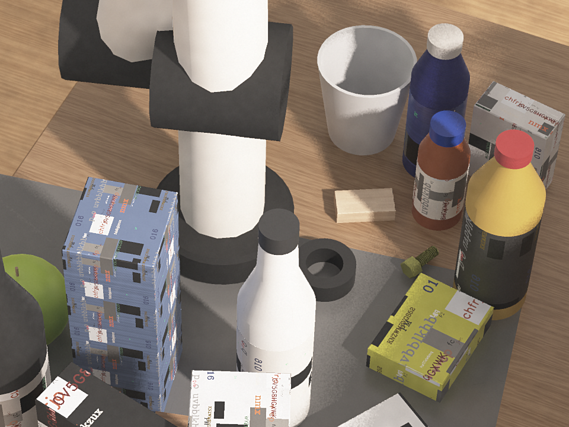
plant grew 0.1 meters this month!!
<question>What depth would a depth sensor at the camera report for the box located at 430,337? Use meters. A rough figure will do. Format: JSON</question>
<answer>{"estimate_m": 1.6}</answer>
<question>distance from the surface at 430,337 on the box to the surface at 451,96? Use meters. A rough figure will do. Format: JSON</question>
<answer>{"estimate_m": 0.2}</answer>
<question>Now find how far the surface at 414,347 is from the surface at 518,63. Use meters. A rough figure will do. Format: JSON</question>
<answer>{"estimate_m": 0.4}</answer>
